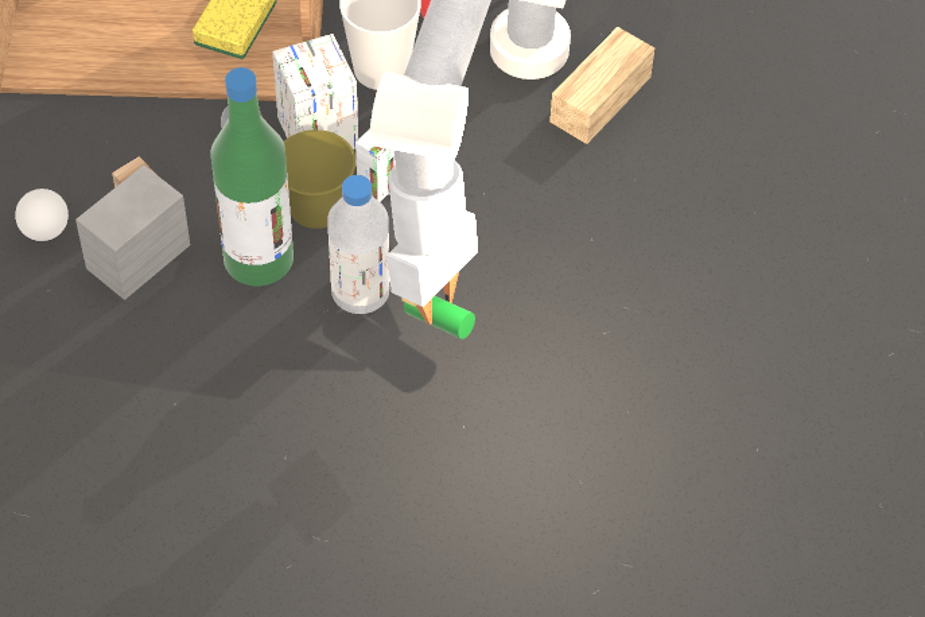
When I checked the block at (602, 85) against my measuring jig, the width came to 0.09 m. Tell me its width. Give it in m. 0.09 m.
